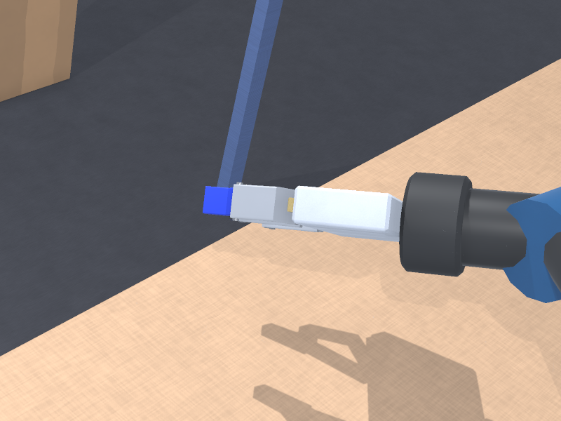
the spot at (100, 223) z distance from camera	2257 mm
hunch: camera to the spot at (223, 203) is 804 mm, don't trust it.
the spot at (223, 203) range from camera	736 mm
